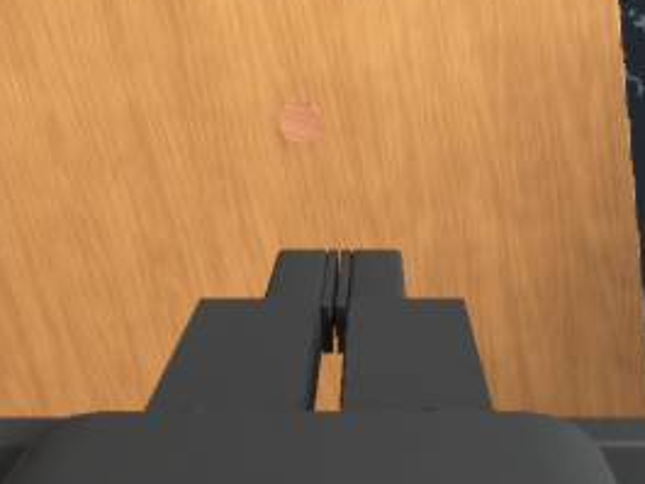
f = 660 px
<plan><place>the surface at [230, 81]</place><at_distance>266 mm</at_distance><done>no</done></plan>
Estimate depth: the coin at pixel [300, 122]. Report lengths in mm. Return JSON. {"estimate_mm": 373}
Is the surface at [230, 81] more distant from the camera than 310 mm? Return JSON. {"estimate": true}
